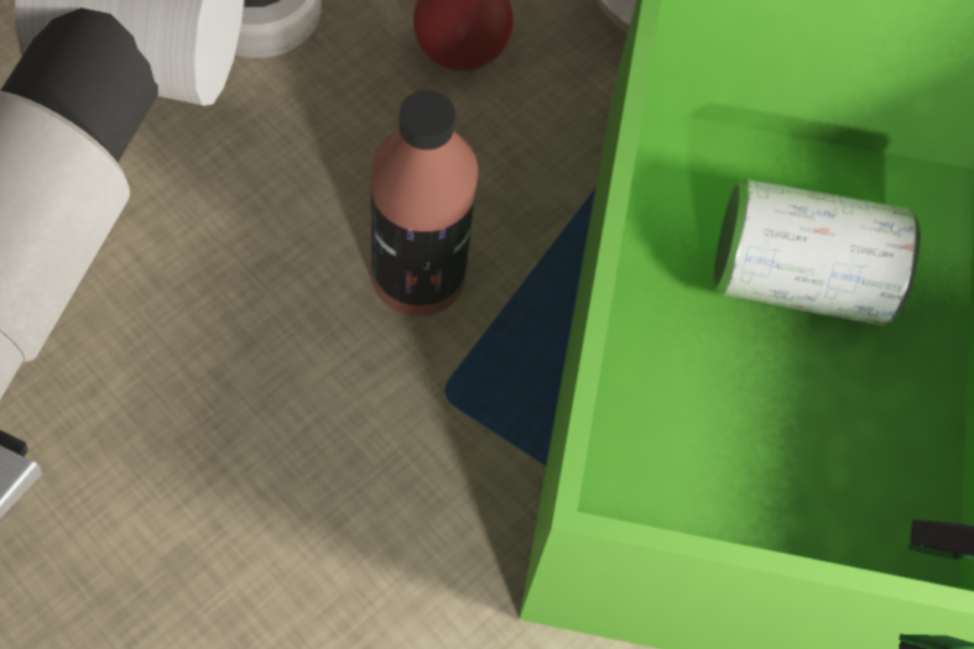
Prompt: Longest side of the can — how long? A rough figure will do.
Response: 12 centimetres.

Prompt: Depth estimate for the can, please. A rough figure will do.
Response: I'd estimate 85 centimetres.

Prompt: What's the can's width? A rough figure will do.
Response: 7 centimetres or so.

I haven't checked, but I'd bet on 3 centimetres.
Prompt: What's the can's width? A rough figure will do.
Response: Something like 7 centimetres.

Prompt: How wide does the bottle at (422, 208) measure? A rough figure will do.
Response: roughly 6 centimetres

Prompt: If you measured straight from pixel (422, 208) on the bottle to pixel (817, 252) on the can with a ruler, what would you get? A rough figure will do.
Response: Approximately 25 centimetres.

